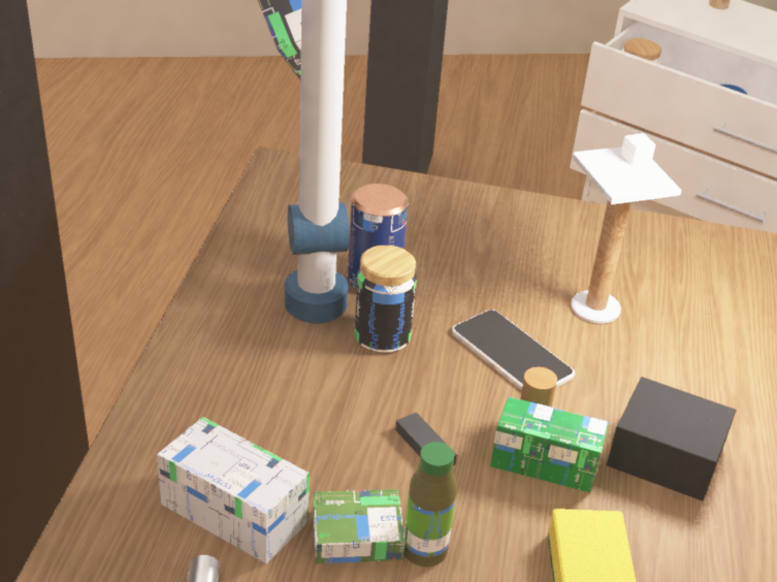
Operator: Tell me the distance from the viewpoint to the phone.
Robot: about 53.6 inches
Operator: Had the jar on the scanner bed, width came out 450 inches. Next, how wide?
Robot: It looks closer to 2.5 inches, so I'd double-check that 450 inches.
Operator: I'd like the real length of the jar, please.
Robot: about 4.7 inches
